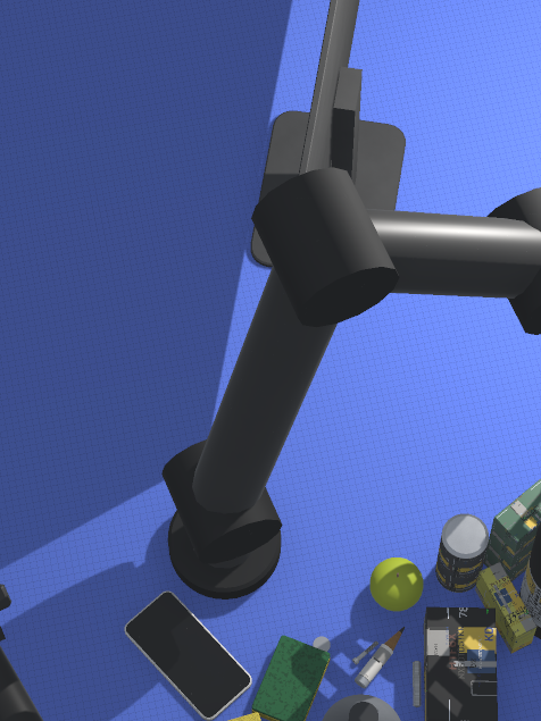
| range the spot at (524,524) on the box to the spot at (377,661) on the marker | 25 cm |
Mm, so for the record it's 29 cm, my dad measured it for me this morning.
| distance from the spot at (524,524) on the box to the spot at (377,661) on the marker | 29 cm |
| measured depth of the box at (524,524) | 320 cm |
